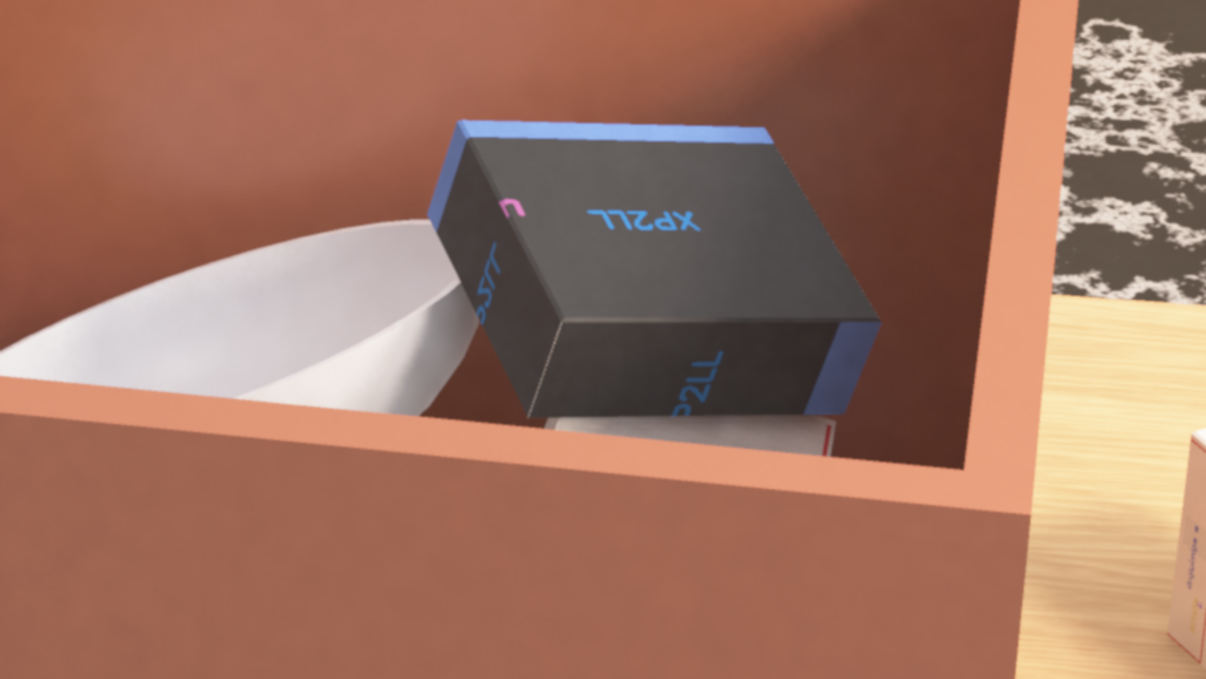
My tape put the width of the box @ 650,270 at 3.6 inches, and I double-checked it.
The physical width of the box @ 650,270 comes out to 3.6 inches.
